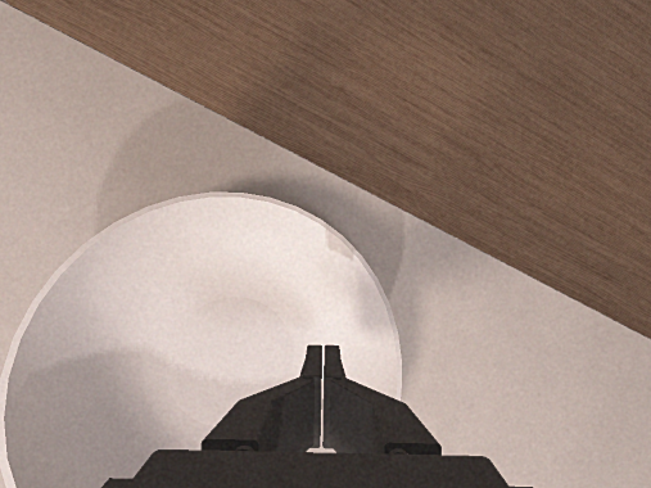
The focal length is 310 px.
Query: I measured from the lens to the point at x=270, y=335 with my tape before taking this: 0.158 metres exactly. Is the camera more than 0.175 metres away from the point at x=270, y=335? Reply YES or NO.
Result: NO
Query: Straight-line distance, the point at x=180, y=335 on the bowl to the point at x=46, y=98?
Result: 0.14 metres
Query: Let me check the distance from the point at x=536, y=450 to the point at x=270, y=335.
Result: 0.169 metres
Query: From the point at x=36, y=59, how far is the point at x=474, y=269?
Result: 0.273 metres
